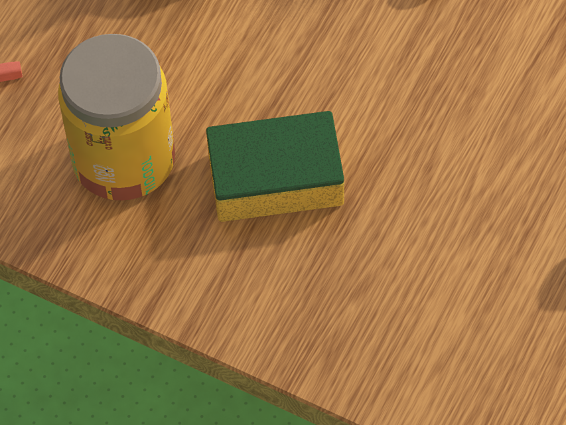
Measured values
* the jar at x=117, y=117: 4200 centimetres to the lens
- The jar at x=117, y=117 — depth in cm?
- It looks closer to 155 centimetres, so I'd double-check that 4200 centimetres.
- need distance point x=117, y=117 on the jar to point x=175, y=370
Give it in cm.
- 99 centimetres
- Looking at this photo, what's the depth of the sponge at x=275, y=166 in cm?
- 161 centimetres
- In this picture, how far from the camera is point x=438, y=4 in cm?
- 172 centimetres
